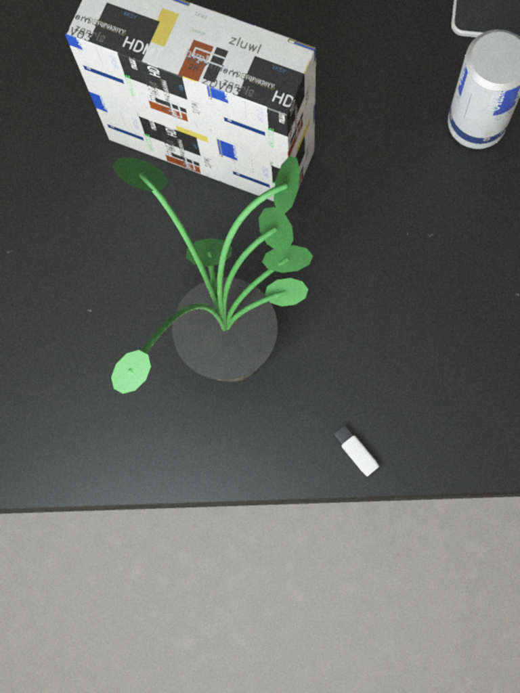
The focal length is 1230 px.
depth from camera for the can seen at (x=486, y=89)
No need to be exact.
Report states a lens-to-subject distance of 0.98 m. 0.98 m
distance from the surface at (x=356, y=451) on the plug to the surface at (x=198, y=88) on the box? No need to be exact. 0.33 m
